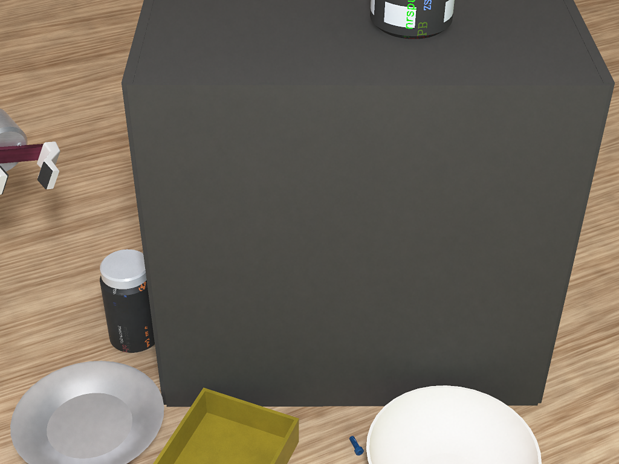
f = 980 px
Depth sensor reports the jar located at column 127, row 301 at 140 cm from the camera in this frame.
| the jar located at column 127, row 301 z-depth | 140 cm |
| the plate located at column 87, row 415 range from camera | 137.2 cm |
